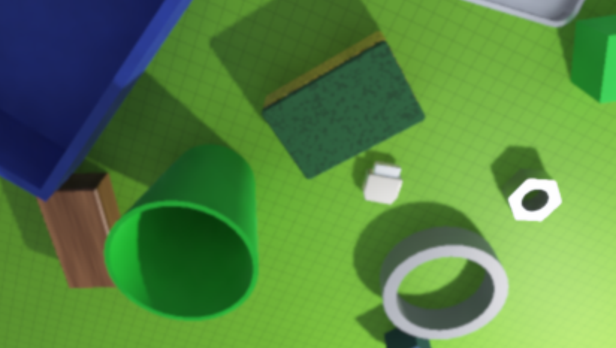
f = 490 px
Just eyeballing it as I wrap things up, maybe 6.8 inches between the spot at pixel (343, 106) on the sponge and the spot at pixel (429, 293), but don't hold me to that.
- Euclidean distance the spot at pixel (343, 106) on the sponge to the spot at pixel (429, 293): 7.7 inches
